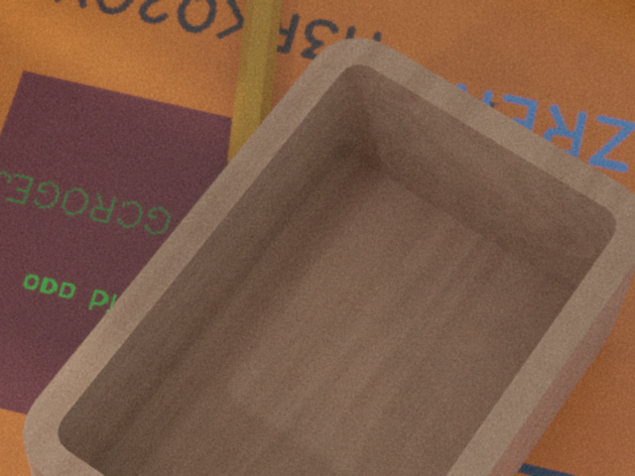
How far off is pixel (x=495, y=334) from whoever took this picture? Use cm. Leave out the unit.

45.7

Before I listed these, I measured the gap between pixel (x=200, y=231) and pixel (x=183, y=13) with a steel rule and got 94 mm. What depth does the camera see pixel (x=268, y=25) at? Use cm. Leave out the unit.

48.5

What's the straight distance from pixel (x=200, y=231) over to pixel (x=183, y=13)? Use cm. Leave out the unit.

9.4

